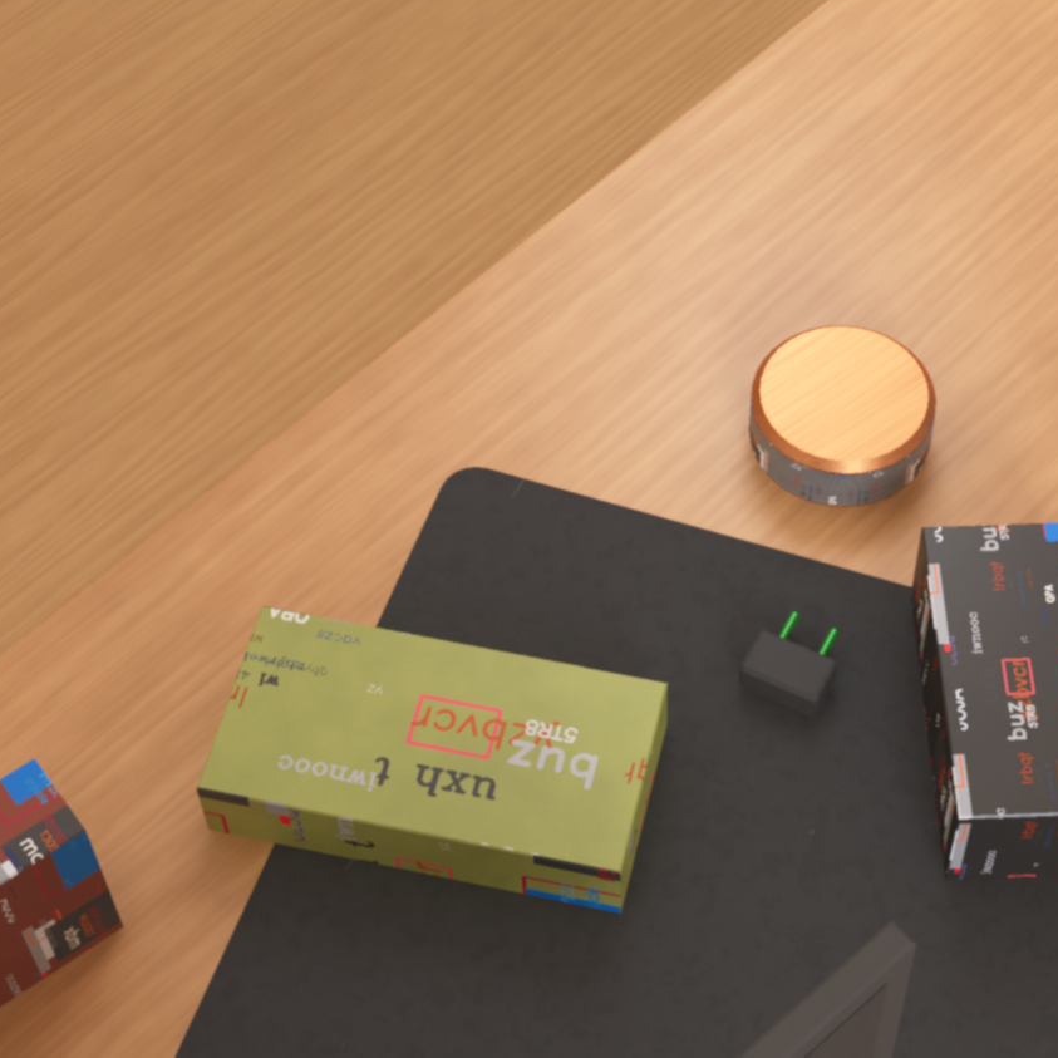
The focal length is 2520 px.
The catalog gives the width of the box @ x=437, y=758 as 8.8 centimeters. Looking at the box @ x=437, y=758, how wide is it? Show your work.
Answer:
True size = 8.8 cm, as given
So the width is 8.8 cm.
